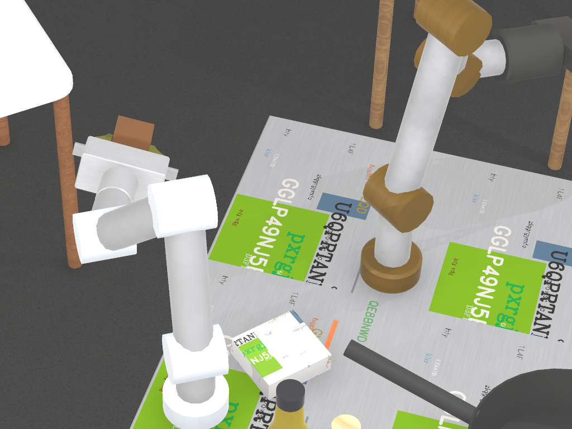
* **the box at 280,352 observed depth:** 2.03 m.
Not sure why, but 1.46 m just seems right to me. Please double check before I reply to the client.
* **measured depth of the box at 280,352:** 2.03 m.
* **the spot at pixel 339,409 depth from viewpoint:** 2 m.
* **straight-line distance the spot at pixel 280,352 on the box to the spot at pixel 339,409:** 0.1 m.
